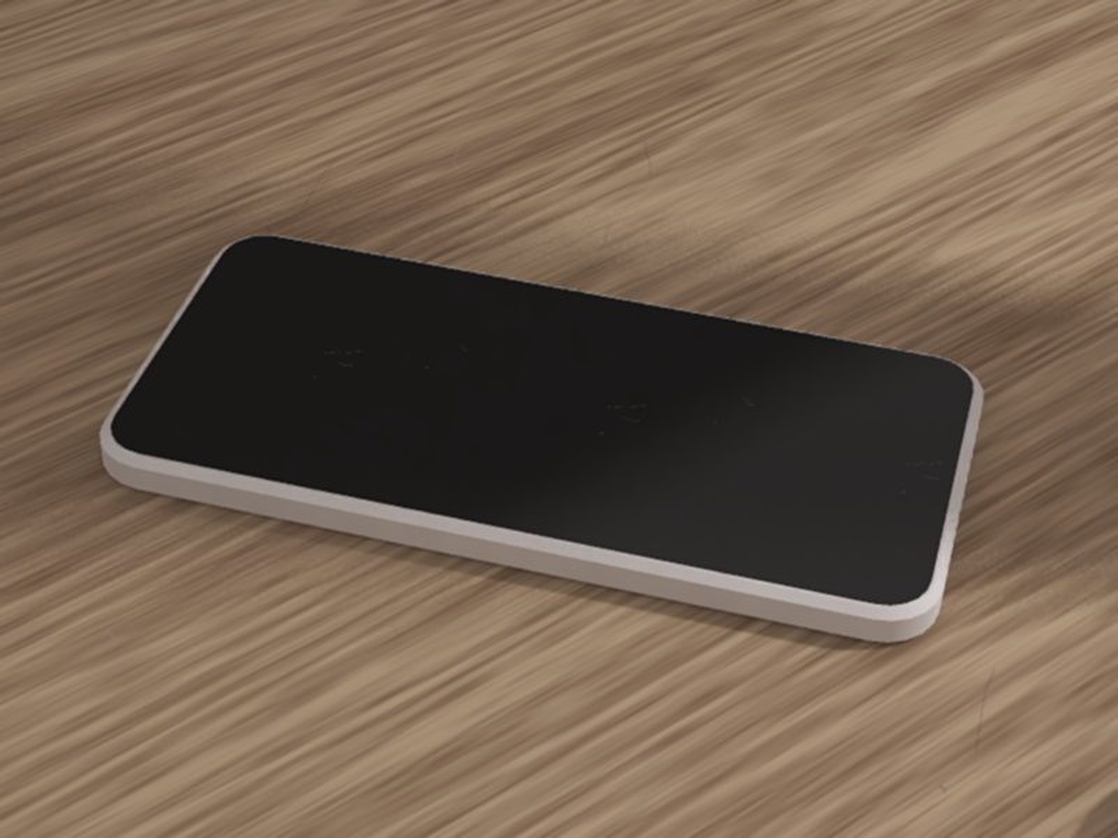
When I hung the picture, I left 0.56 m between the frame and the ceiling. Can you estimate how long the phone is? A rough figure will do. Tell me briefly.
0.15 m end to end.
